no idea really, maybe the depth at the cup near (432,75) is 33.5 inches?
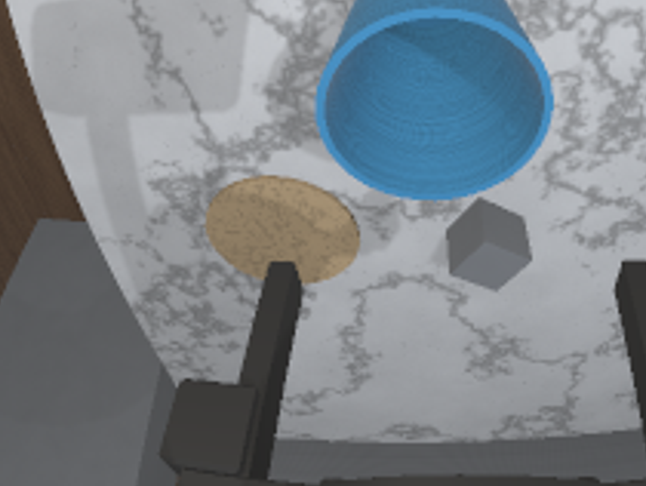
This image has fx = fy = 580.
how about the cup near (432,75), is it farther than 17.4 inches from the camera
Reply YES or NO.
NO
